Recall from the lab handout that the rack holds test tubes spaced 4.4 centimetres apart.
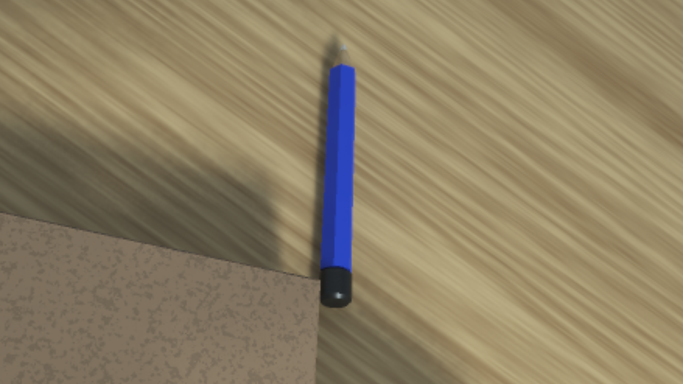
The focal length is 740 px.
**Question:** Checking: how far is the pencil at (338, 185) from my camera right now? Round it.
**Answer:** ~22 centimetres

